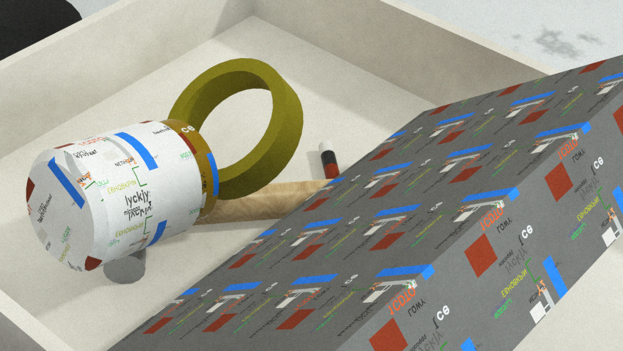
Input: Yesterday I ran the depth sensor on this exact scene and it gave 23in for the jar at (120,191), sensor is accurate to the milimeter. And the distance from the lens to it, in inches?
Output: 23in
